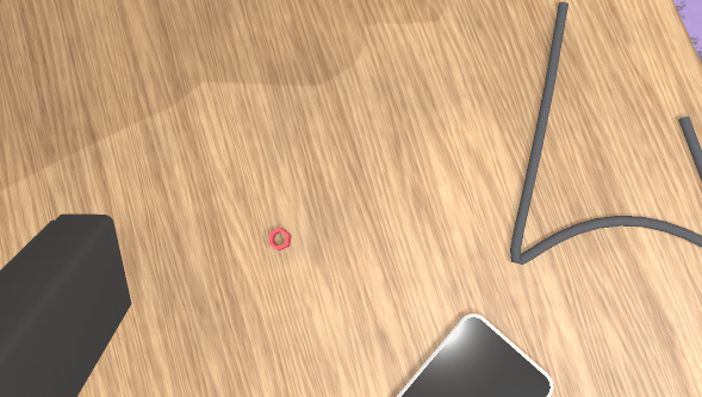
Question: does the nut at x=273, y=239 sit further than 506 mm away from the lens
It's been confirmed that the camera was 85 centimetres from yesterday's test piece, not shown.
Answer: No

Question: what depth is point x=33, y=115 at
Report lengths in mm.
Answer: The depth of point x=33, y=115 is 442 mm.

